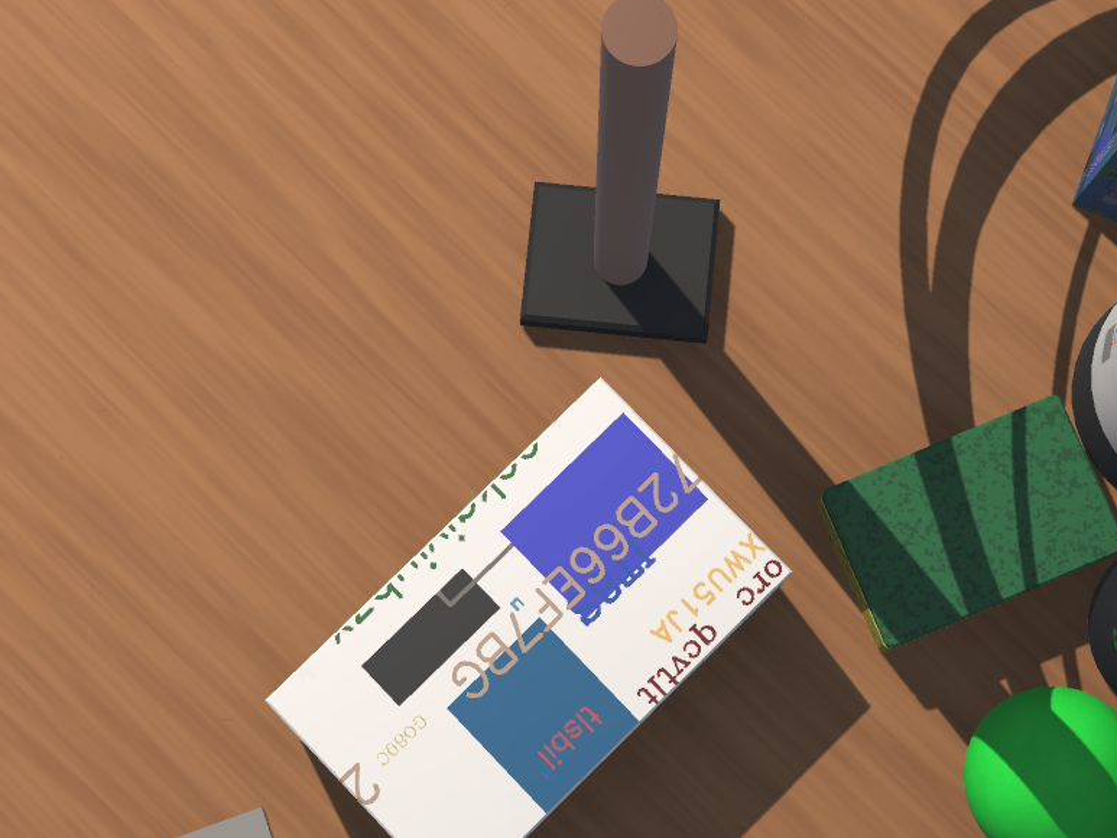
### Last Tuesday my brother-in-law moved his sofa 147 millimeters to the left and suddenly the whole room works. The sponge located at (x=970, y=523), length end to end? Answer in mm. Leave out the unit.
94

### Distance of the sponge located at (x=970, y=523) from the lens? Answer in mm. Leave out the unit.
968

